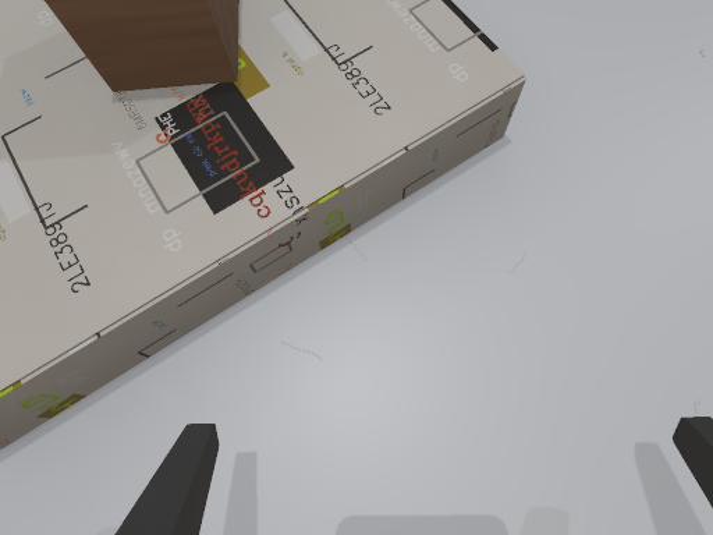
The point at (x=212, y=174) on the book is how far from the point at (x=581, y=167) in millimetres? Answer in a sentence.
The vector from the point at (x=212, y=174) on the book to the point at (x=581, y=167) has a length of 116 millimeters.
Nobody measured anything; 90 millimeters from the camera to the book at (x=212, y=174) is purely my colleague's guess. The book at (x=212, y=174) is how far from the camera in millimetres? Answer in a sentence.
Along the camera's viewing axis, the book at (x=212, y=174) is 134 millimeters out.
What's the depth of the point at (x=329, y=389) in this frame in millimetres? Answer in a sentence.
The camera is separated from the point at (x=329, y=389) by 142 millimeters.
